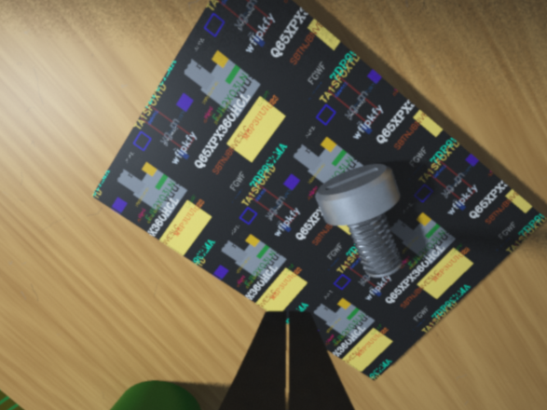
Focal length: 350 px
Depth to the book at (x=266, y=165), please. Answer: 18.7 centimeters.
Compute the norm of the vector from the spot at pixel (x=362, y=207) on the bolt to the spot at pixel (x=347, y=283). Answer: 7 centimeters.
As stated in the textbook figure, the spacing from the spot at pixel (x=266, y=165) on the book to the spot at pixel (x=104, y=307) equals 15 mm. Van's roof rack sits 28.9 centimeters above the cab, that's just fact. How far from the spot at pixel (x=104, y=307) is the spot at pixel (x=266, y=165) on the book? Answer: Roughly 15 centimeters. The 15 mm figure must have the wrong number or unit.
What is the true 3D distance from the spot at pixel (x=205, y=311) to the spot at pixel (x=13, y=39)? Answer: 18.9 centimeters.
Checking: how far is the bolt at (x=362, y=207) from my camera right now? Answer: 15.3 centimeters.
